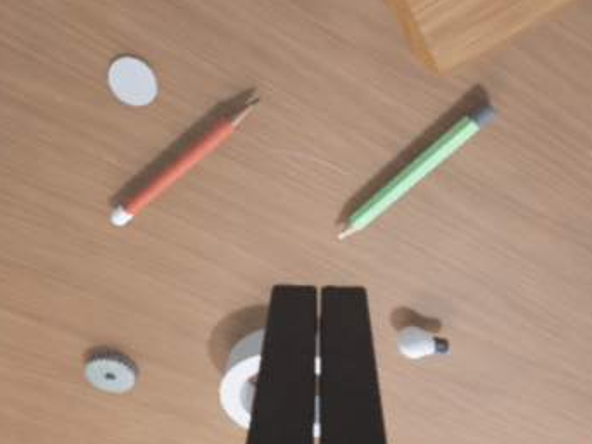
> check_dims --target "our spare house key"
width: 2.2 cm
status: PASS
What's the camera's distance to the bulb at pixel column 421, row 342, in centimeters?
Approx. 27.6 centimeters.
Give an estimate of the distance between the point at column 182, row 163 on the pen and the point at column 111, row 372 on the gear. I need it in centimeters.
Approx. 20.4 centimeters.
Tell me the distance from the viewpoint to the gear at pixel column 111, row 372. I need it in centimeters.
Approx. 32.9 centimeters.
